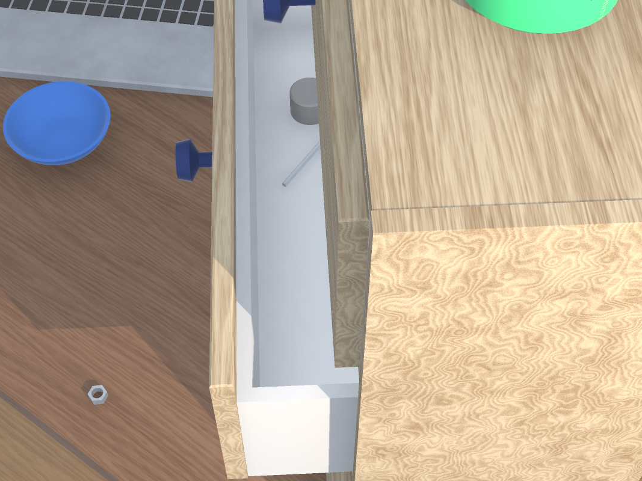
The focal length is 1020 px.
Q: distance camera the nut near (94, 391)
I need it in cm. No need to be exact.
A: 79 centimeters
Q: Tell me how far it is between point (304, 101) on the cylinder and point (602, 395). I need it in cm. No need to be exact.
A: 33 centimeters
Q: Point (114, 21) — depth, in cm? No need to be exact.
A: 101 centimeters
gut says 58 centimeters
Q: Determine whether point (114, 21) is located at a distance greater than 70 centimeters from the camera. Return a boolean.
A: true
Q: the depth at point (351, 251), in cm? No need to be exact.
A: 41 centimeters
